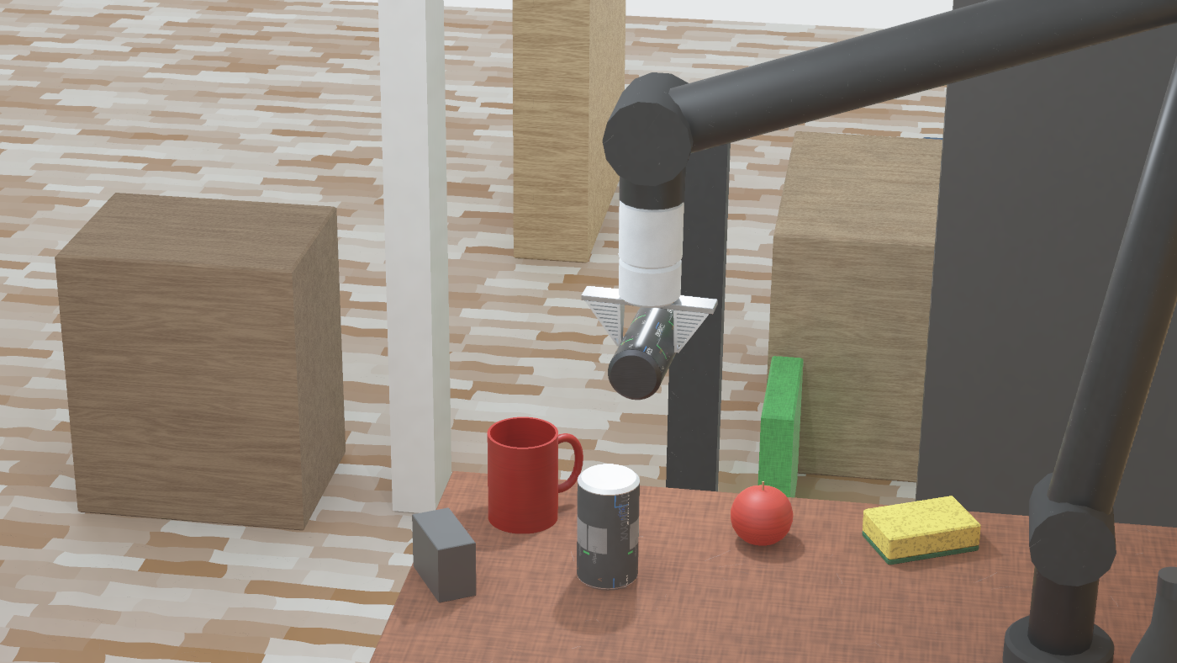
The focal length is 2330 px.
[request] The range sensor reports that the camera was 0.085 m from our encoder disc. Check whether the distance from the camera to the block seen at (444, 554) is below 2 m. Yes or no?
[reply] no
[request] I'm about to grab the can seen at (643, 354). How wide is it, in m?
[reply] 0.05 m
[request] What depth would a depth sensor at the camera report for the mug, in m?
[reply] 2.58 m
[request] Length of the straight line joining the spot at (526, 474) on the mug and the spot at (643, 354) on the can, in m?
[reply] 0.39 m
